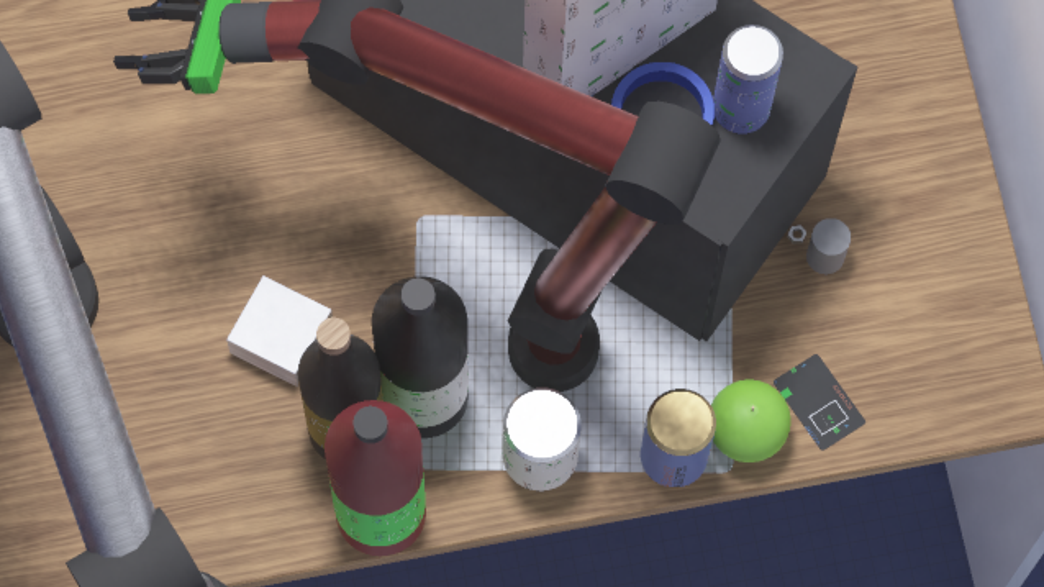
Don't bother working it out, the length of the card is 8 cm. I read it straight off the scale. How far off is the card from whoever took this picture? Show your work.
True size = 8.0 cm, as given
Opposite edges: (794, 367), (844, 437)
Apparent size = sqrt((844 - 794)^2 + (437 - 367)^2) = 86 px
Focal length: about 3190 px
Distance from the camera = focal length * true size / apparent size = 3190 * 8.0 / 86 = 296.7 cm
